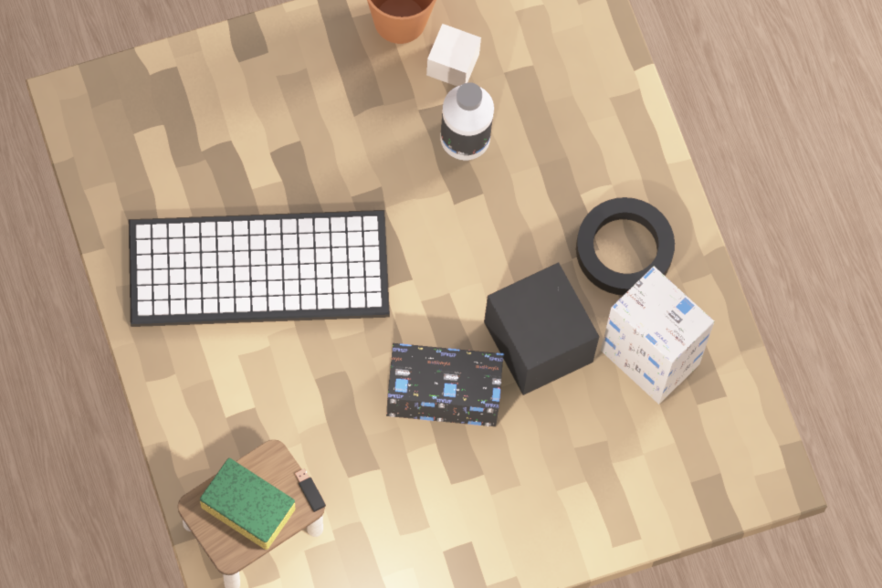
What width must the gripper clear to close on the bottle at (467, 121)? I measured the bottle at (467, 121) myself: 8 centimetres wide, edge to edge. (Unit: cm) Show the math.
True size ≈ 8.0 cm, as given
There's nothing to calculate: the width is 8.0 cm.
